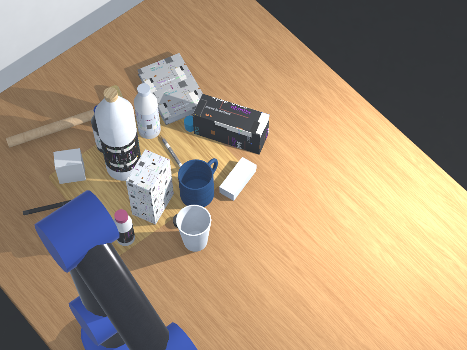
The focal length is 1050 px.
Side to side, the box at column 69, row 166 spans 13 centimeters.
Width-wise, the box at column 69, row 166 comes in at 13 centimeters.
